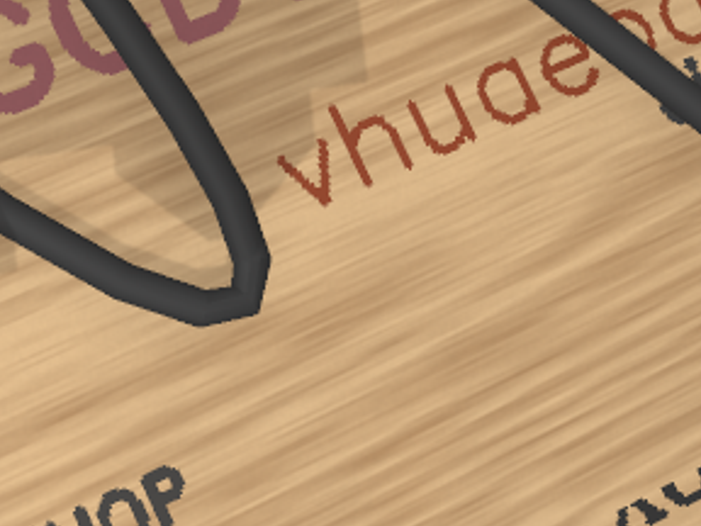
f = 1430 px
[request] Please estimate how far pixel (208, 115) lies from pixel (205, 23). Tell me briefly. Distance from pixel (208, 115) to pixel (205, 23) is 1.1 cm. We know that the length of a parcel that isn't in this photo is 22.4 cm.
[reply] Straight line: 1.1 cm.
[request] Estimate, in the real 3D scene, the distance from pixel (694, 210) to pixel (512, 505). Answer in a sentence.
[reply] It comes to 4.3 cm.
